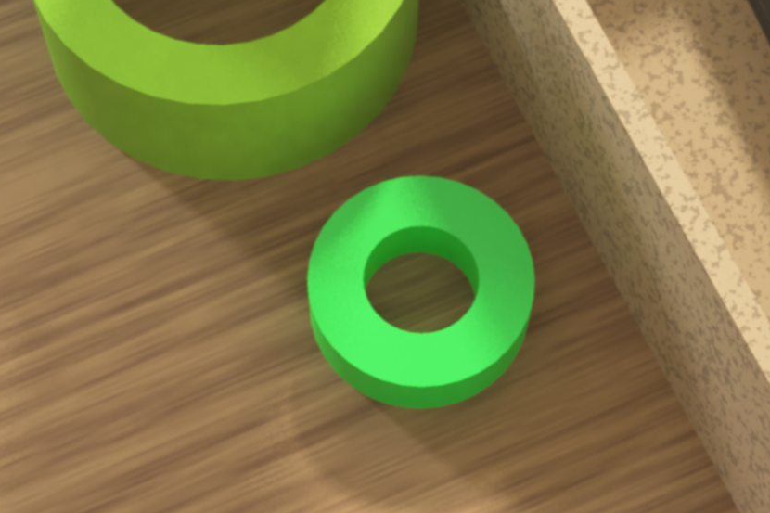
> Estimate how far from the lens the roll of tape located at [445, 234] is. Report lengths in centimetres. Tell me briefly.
55.7 cm or so.
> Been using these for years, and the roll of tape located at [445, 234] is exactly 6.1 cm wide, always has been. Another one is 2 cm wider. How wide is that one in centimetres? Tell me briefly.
That would be 8.1 cm.
